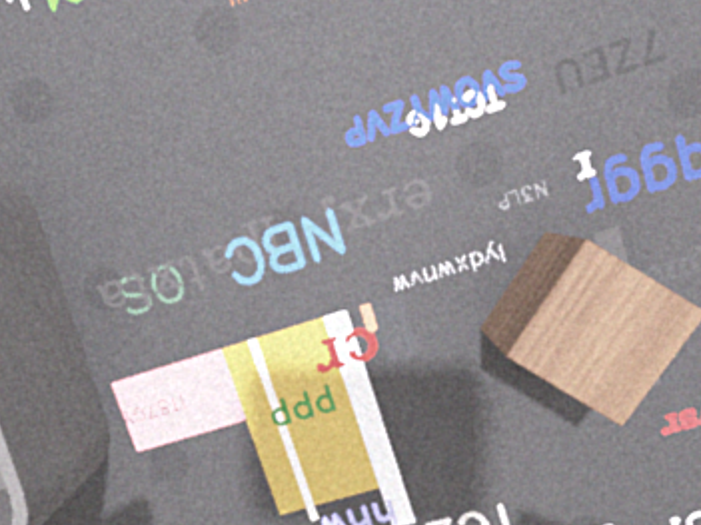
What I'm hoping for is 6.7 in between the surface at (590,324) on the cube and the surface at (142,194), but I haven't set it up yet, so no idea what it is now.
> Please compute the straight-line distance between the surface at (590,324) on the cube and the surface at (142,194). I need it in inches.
4.8 in
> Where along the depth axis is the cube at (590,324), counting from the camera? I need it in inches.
5.6 in
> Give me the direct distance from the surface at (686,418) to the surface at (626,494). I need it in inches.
1.1 in
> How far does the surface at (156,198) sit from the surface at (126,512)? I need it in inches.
3.8 in
